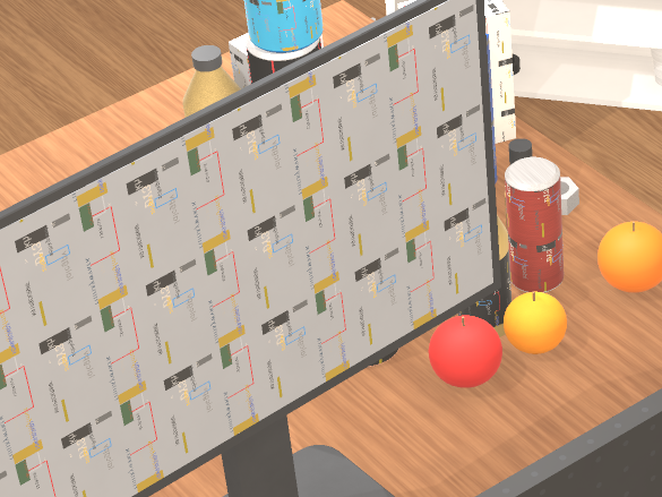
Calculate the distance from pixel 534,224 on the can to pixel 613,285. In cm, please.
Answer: Straight line: 10 centimeters.
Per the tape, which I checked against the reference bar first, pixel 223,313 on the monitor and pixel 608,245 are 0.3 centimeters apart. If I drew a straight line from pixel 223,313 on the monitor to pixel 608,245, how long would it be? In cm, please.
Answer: About 53 centimeters, going by the photo. Is 0.3 centimeters a typo?
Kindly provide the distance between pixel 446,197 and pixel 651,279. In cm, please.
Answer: That's roughly 36 centimeters.
